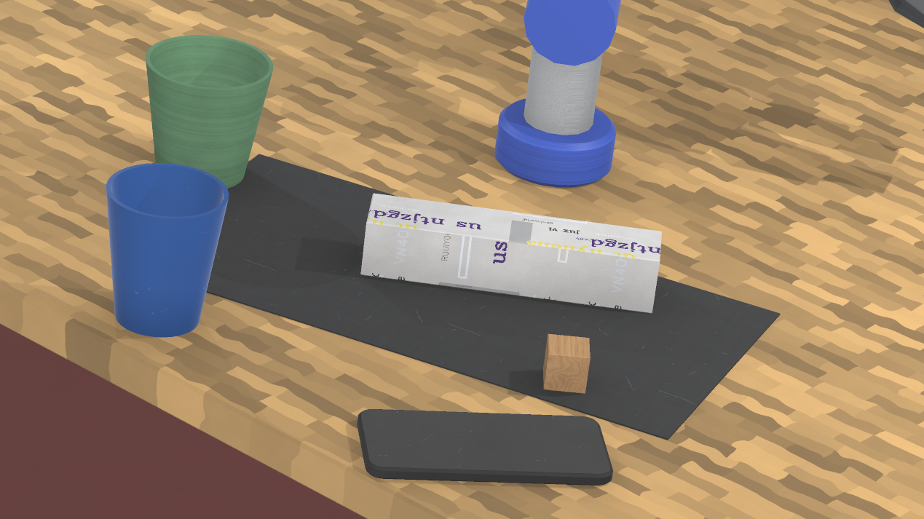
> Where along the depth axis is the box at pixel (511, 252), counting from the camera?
2.61 m
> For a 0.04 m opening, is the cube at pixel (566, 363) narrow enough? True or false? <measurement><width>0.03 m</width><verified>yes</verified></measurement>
True
